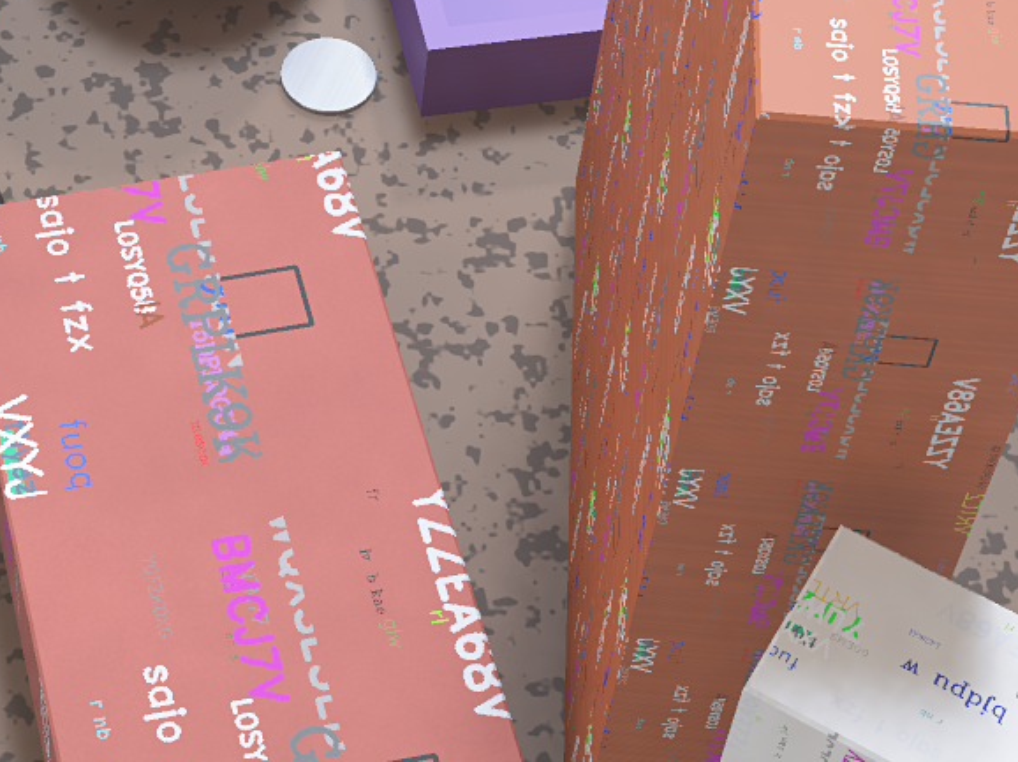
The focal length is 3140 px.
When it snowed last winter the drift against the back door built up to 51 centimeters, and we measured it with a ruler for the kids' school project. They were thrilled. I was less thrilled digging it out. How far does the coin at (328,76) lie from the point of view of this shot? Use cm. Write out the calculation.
Real size ≈ 2.5 cm
Opposite edges: (280, 77), (376, 77)
Size in the image = 376 - 280 = 96 px
Depth = focal length * real size / size in the image = 3140 * 2.5 / 96 = 81.8 cm
